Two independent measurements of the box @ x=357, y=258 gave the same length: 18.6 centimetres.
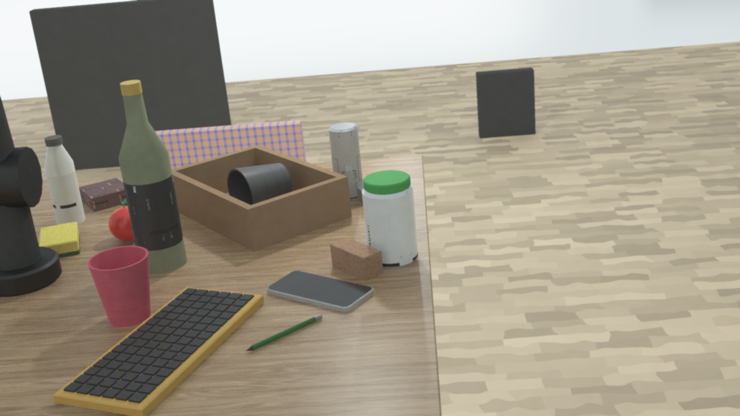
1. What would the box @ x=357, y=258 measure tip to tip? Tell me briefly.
18.6 centimetres.
